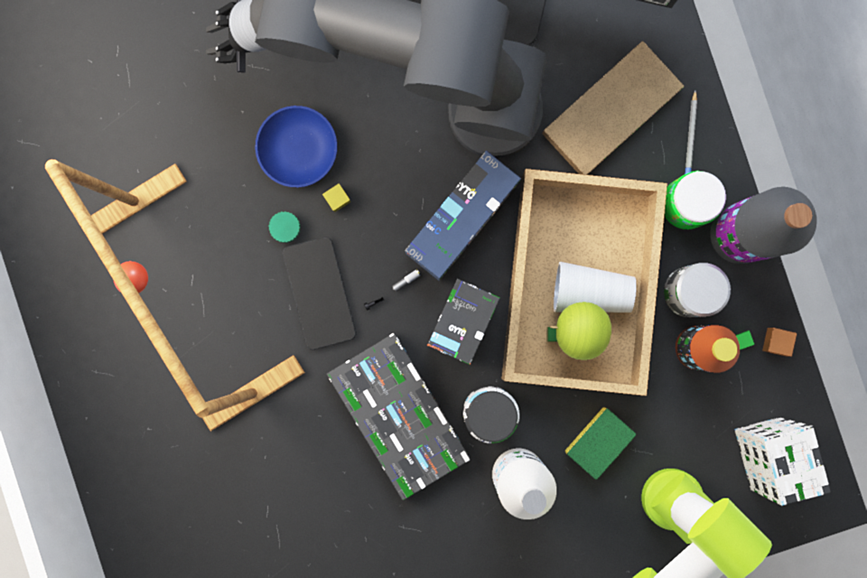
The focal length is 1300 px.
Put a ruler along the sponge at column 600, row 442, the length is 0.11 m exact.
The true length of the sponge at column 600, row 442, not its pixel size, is 0.11 m.
